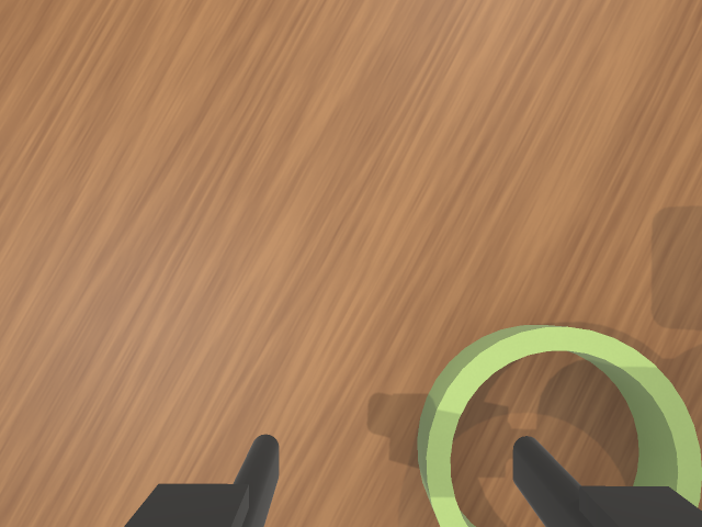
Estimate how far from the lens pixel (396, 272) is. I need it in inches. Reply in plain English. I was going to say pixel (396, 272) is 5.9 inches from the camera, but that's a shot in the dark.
Estimated at 8.1 inches.
